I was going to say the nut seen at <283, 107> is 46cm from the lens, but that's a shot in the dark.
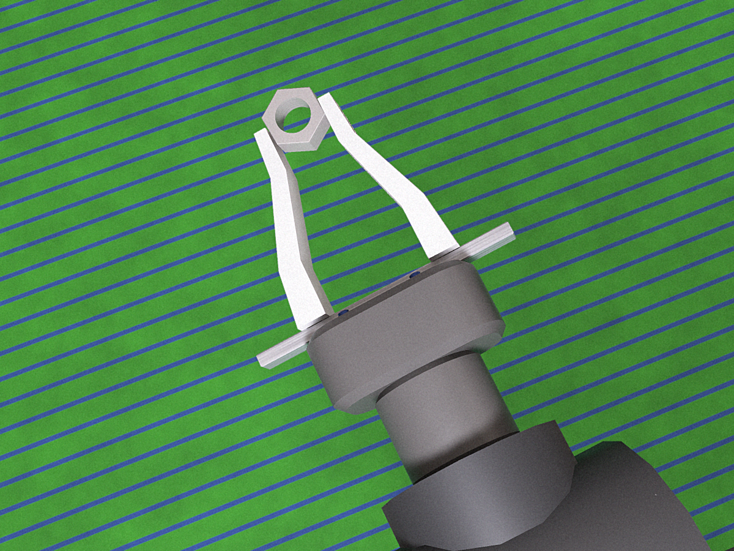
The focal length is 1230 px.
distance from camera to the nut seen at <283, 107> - 55.7cm
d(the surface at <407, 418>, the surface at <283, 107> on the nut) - 15.6cm
